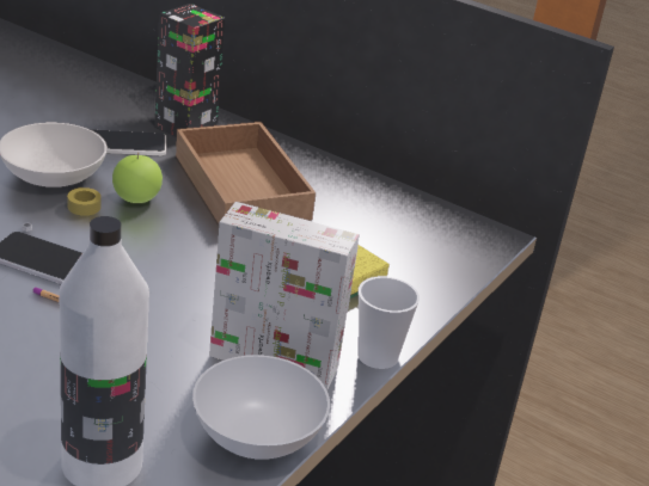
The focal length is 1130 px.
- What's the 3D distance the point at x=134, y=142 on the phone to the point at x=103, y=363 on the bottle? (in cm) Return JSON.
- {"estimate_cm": 80}
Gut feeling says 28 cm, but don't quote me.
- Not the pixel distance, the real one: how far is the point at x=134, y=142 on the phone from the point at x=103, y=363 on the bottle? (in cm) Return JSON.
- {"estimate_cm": 80}
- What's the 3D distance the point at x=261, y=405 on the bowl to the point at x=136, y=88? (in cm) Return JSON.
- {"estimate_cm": 88.5}
